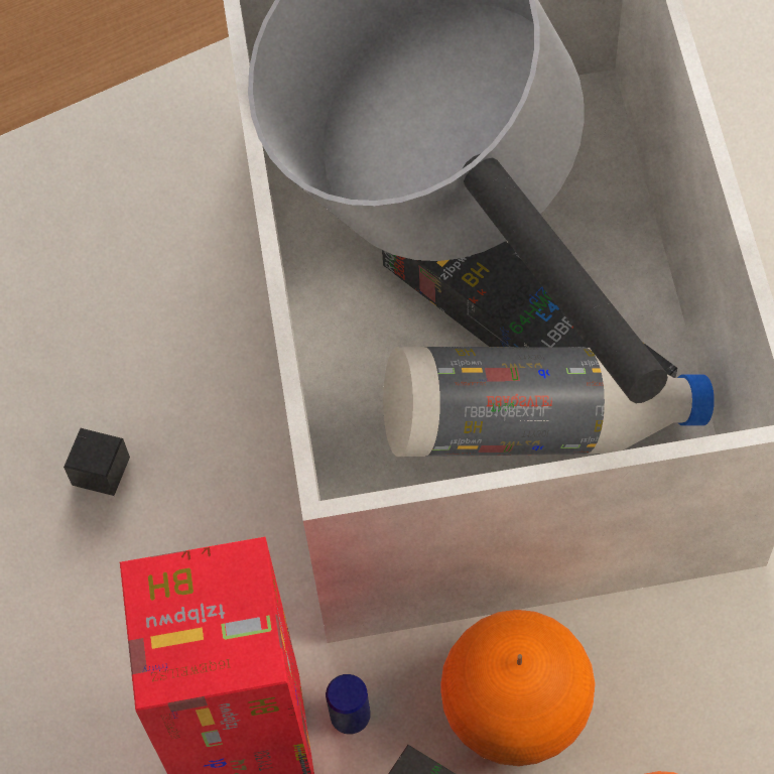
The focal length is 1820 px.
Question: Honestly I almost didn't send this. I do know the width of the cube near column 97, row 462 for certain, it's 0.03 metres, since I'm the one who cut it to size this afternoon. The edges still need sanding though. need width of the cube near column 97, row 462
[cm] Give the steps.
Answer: Actual size ≈ 3.0 cm (as stated)
No estimate is needed, so the answer is 3.0 cm.
